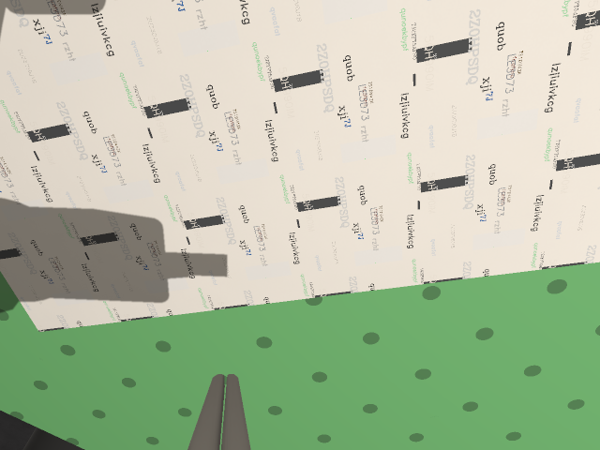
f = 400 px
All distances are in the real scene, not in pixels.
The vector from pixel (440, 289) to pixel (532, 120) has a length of 86mm.
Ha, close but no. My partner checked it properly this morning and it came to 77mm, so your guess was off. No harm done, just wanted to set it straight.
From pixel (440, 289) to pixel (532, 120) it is 77mm.
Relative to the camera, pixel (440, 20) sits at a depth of 133mm.
